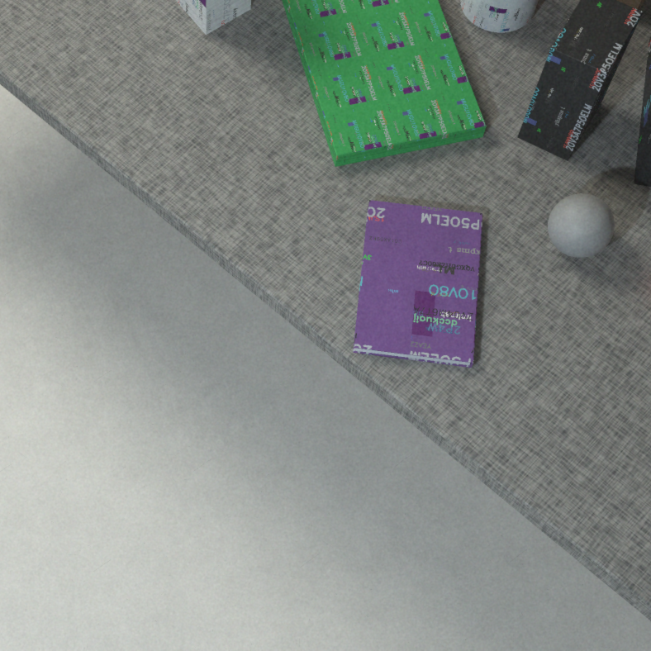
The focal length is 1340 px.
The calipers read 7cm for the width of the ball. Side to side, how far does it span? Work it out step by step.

Real size = 7.0 cm (your figure)
So the width is 7.0 cm.
